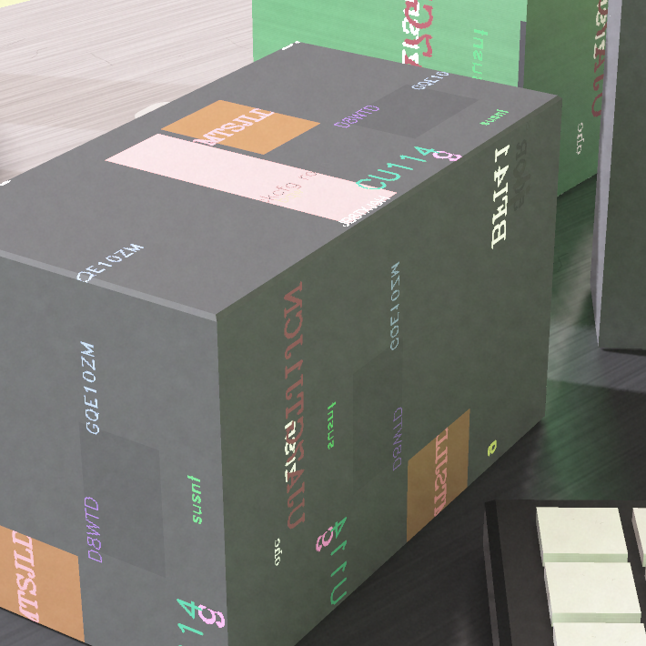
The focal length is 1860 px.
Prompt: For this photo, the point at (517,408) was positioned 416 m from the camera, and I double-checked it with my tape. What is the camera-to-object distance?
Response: It looks closer to 416 millimeters, so I'd double-check that 416 m.

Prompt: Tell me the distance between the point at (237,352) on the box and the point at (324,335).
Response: Looks like 28 millimeters.

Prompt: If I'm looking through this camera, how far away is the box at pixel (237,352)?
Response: The camera is 310 millimeters from the box at pixel (237,352).

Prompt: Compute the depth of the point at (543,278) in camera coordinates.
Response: It's about 410 millimeters away.

